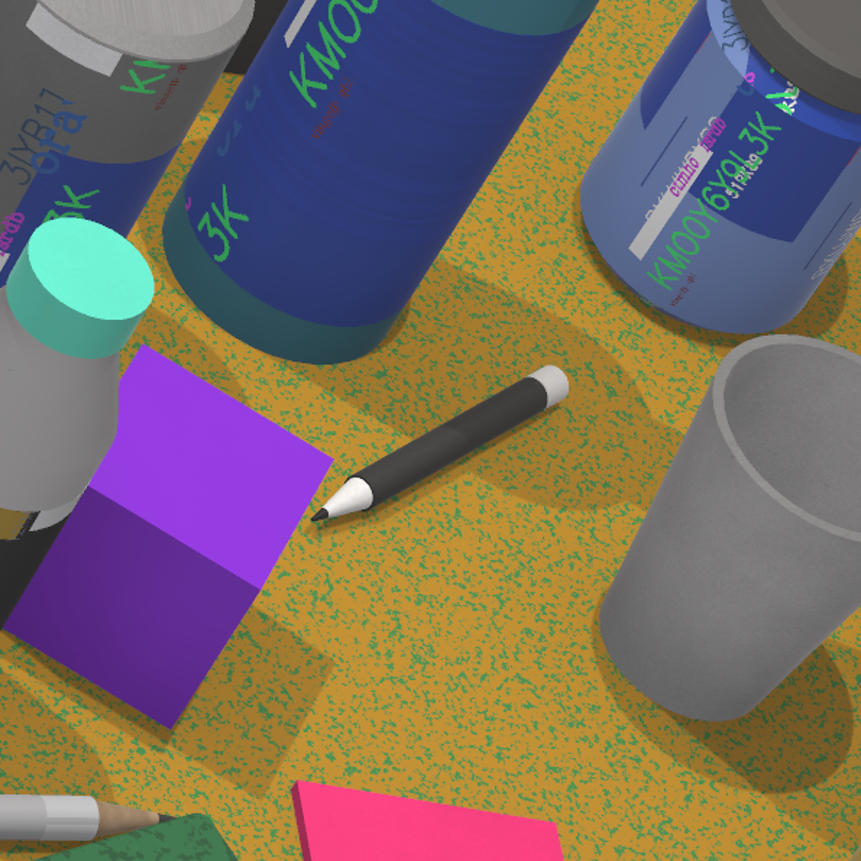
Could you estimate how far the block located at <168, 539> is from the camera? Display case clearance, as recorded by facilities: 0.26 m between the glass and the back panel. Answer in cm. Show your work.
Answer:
Physical span ≈ 4.7 cm
Edge pixels: (84, 492), (255, 596)
Span in pixels = √((255 − 84)² + (596 − 492)²) = 200 px
Focal length ≈ 5820 px
Depth = focal length × physical span / span in pixels = 5820 × 4.7 / 200 = 136.8 cm
